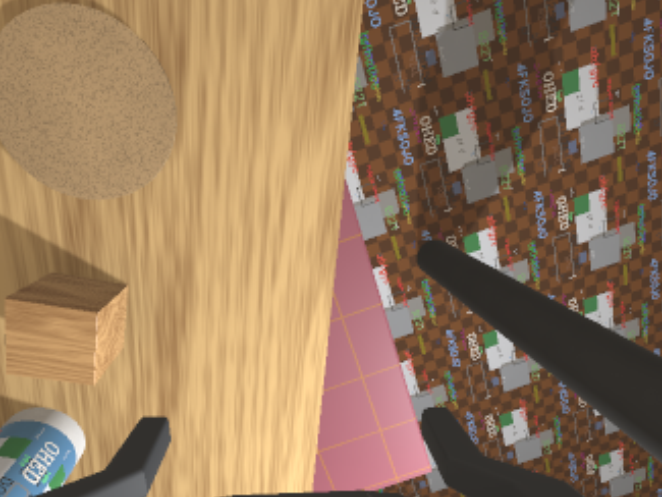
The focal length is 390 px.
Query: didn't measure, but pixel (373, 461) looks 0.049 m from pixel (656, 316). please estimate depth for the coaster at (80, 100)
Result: 0.223 m
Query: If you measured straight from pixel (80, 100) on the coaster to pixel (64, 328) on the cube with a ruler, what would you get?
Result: 0.131 m
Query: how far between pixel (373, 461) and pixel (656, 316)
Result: 1.21 m
